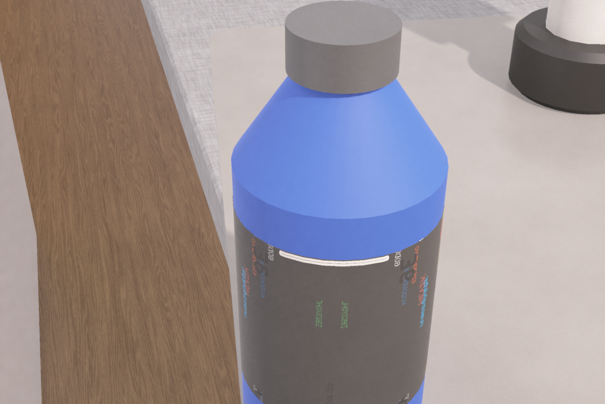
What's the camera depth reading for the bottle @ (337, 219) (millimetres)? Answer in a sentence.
The bottle @ (337, 219) sits about 218 mm away.

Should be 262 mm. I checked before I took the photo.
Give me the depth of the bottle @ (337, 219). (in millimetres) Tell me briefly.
262 mm, as you mentioned.

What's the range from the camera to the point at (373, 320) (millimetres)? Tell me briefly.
Depth: 287 mm.

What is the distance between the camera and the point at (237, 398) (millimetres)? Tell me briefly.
1848 mm from the camera.

